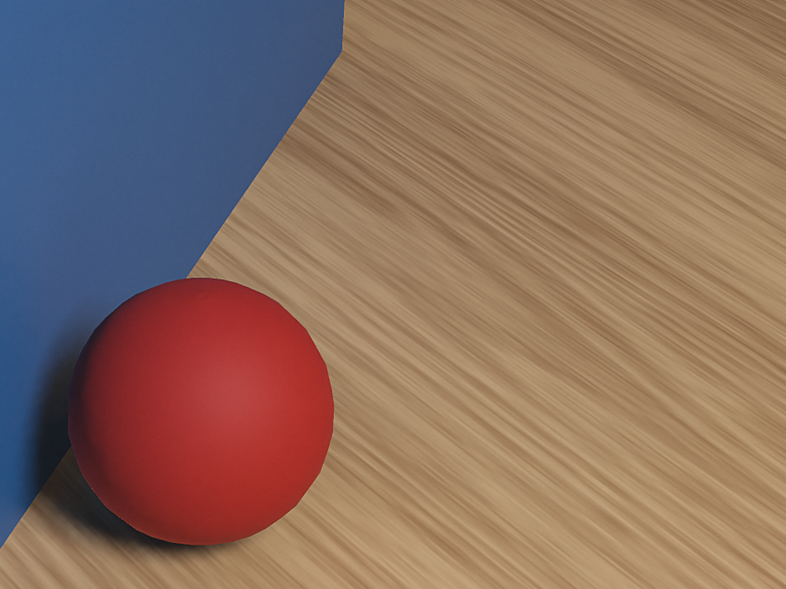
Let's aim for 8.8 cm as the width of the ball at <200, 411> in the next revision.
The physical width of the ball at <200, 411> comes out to 4.8 cm.
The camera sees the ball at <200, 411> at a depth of 44.7 cm.
